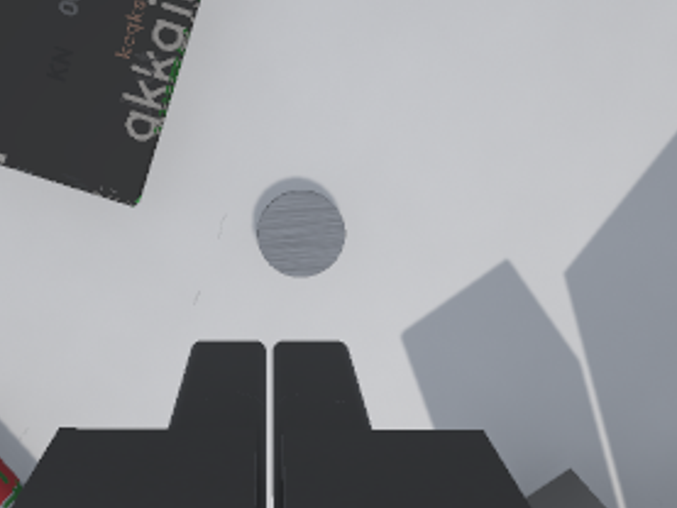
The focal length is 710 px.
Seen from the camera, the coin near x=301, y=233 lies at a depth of 8 inches.
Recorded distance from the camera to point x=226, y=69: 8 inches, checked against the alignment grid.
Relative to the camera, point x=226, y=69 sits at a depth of 8 inches.
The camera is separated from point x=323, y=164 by 8.4 inches.
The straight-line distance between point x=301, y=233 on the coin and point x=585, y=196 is 3.4 inches.
